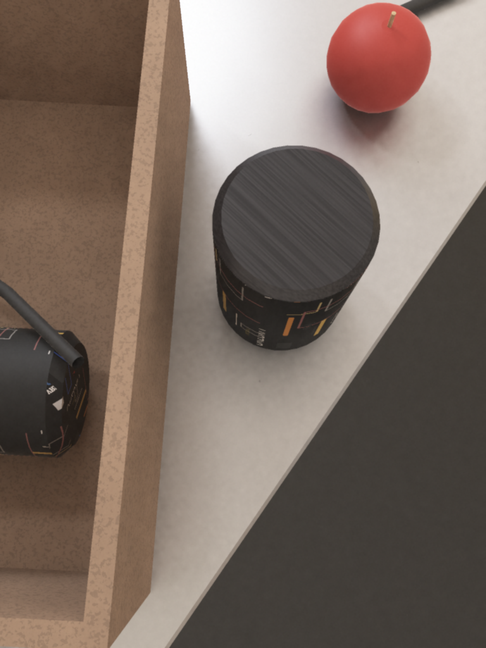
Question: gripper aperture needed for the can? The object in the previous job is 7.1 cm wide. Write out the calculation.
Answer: Depth ≈ 27.4 cm
Opposite edges: (215, 200), (354, 287)
Size in the image = sqrt((354 - 215)^2 + (287 - 200)^2) = 164 px
Focal length ≈ 620 px
Physical size = depth * size in the image / focal length = 27.4 * 164 / 620 = 7.2 cm
